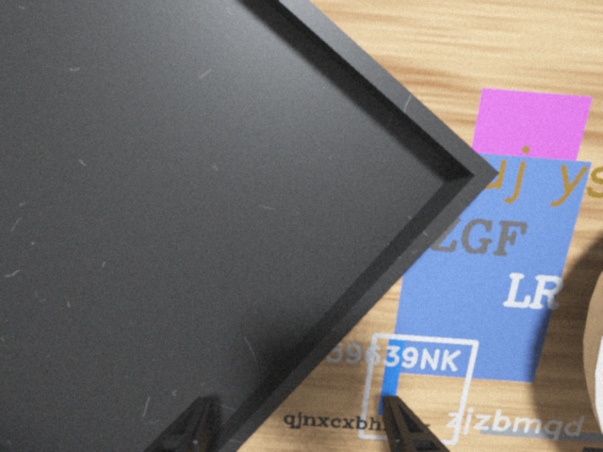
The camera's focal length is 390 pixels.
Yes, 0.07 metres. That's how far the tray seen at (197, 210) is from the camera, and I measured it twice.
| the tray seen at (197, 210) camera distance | 0.07 metres |
